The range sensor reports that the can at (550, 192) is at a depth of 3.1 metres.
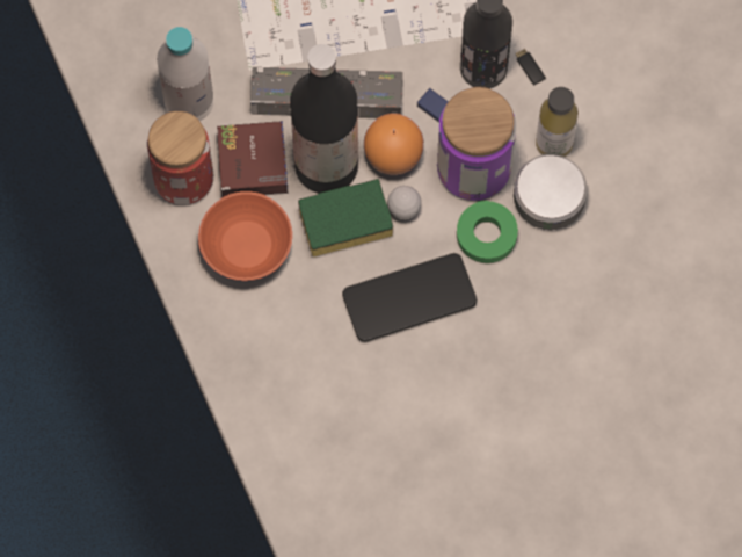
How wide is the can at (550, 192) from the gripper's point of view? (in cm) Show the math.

Depth ≈ 310.0 cm, as given
Edge pixels: (514, 192), (586, 192)
Size in the image = 586 − 514 = 72 px
Focal length ≈ 2640 px
Real size = depth × size in the image / focal length = 310.0 × 72 / 2640 = 8.5 cm
